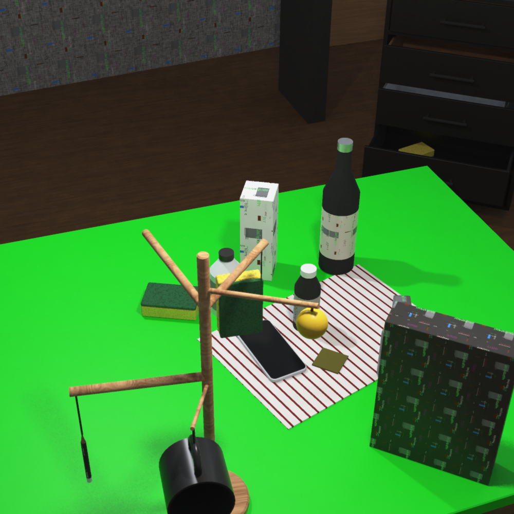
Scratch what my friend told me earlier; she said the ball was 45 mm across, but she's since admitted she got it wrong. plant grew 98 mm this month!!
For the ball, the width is 38 mm.
